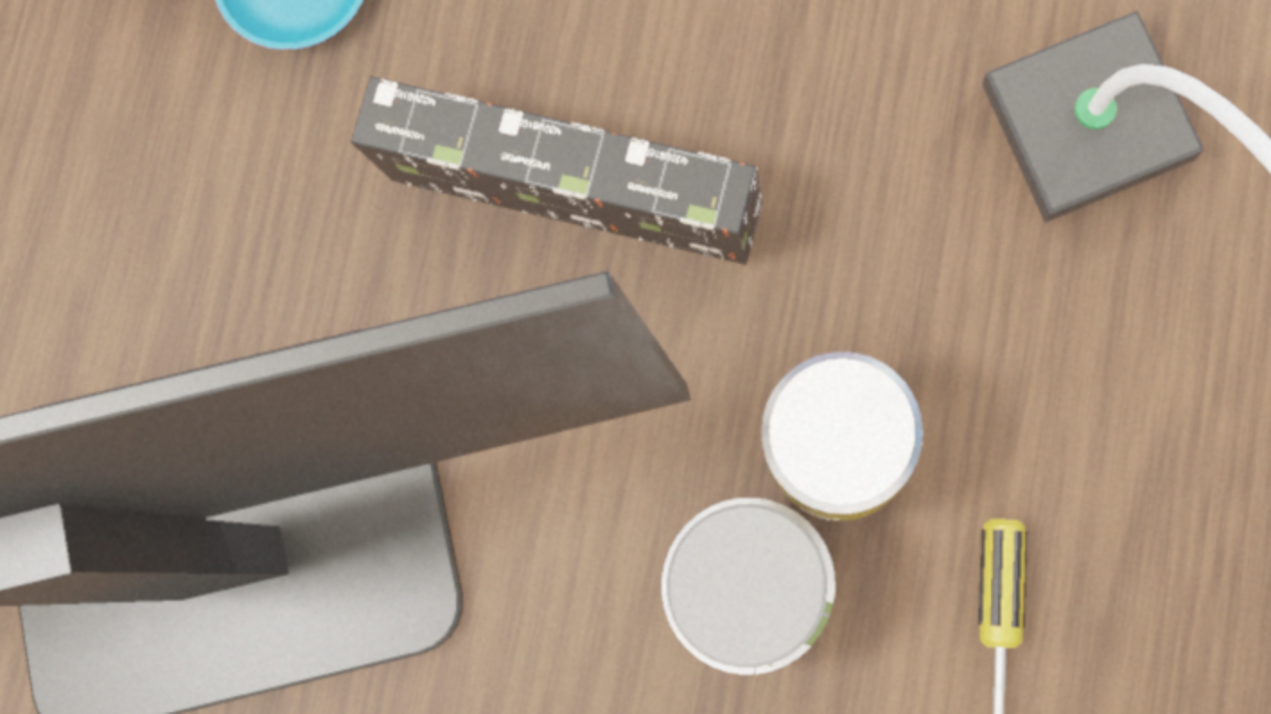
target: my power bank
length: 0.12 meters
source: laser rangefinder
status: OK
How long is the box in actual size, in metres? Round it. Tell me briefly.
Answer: The longest visible dimension of the box is 0.2 meters.
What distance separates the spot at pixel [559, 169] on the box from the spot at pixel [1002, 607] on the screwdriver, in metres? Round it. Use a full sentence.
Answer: Measured in 3D, the distance from the spot at pixel [559, 169] on the box to the spot at pixel [1002, 607] on the screwdriver is 0.31 meters.
